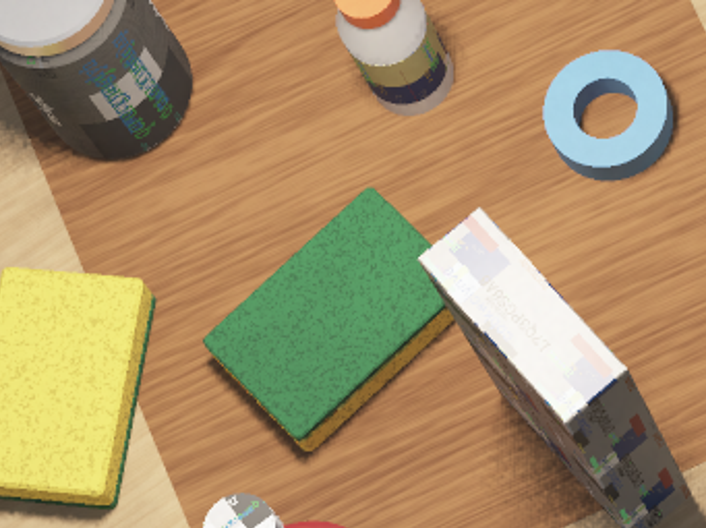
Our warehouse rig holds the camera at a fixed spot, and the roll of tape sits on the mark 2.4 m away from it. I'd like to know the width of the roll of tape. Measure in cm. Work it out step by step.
Distance from the camera = 240.0 cm (from the question)
Opposite edges: (554, 142), (663, 87)
Size in the image = sqrt((663 - 554)**2 + (142 - 87)**2) = 122 px
Focal length ~ 4170 px
Physical size = distance from the camera * size in the image / focal length = 240.0 * 122 / 4170 = 7.0 cm
